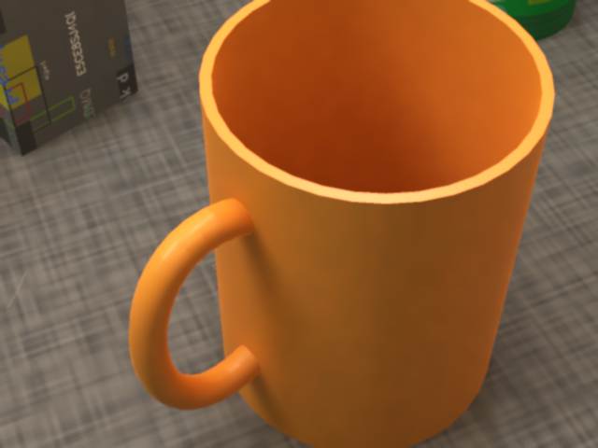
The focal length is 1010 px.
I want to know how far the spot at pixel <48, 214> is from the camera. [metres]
roughly 0.38 metres

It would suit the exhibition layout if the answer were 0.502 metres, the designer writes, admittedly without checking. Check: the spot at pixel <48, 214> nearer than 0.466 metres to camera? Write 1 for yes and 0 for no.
1

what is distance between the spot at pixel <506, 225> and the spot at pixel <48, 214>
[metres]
roughly 0.192 metres

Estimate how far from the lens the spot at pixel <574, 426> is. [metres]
roughly 0.32 metres

